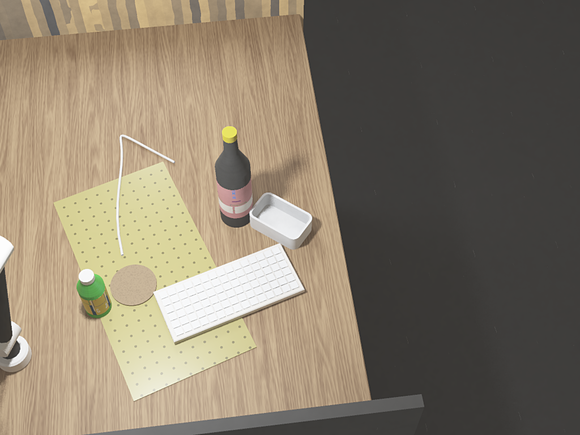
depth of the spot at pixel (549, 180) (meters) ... 3.17
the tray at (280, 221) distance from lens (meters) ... 1.97
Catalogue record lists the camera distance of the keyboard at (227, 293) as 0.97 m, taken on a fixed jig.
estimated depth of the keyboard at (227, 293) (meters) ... 0.97
